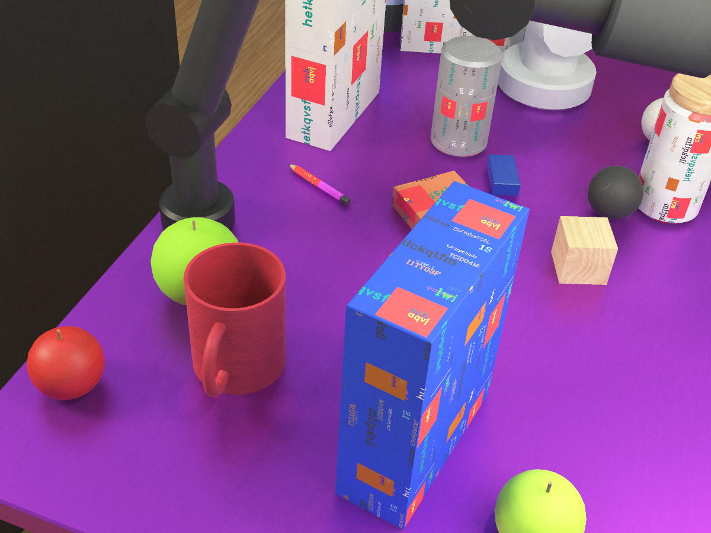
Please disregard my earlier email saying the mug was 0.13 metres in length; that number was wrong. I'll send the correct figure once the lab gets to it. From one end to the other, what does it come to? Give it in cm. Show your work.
Depth: about 76.0 cm
Edge pixels: (231, 243), (246, 393)
Size in the image = sqrt((246 - 231)^2 + (393 - 243)^2) = 151 px
Focal length: about 910 px
True size = depth * size in the image / focal length = 76.0 * 151 / 910 = 12.6 cm
